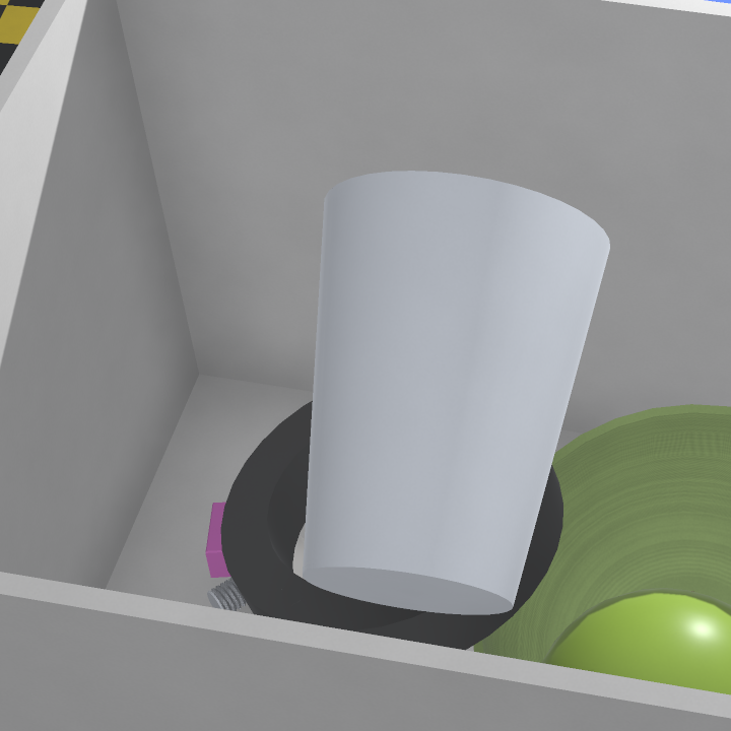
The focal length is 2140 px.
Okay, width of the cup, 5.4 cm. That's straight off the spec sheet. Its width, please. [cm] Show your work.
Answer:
Real size = 5.4 cm (your figure)
Answer: 5.4 cm
